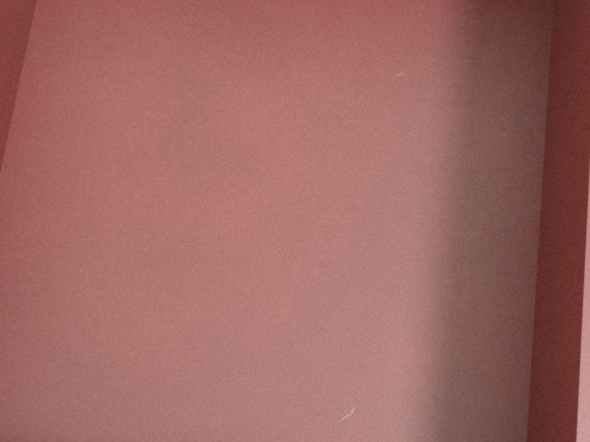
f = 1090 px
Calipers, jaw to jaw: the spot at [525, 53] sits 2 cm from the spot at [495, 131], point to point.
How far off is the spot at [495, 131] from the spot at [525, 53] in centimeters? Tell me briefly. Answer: 2 cm
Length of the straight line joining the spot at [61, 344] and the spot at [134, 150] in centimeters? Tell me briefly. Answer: Straight line: 4.4 cm.
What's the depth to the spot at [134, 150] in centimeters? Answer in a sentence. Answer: That's 23.3 cm.
